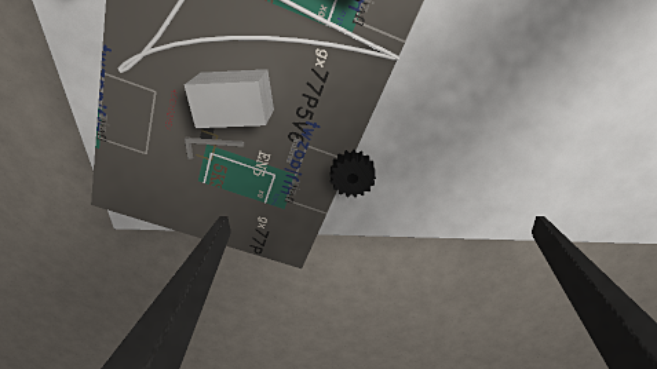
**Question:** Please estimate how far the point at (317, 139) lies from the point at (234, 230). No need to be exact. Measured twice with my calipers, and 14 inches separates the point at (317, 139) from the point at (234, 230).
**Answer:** 14 inches.

